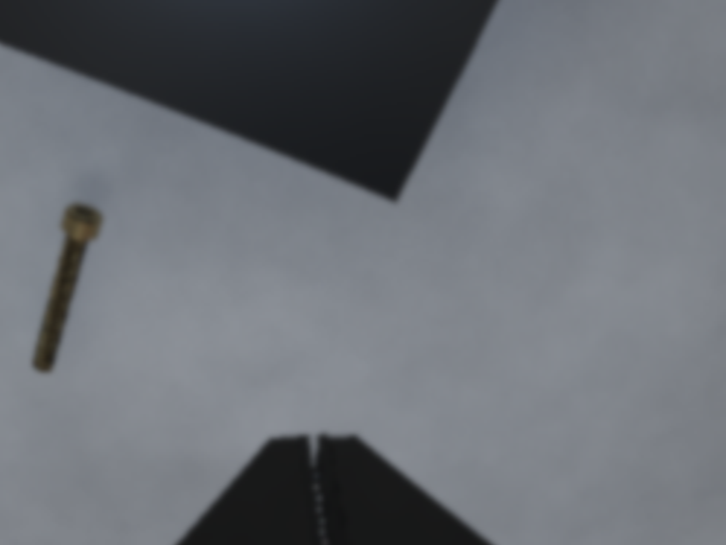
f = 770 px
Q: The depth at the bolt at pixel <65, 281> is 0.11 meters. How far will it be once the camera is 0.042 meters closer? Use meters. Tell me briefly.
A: Going by the figure you gave, it's 0.068 meters.
